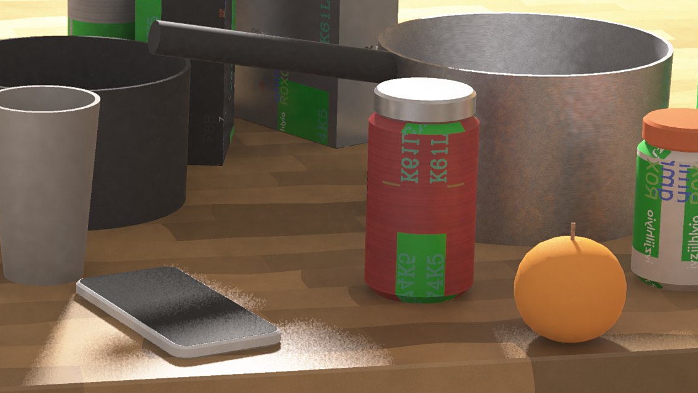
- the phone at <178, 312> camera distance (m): 1.57
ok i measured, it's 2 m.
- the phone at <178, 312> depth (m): 2
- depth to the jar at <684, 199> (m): 2.09
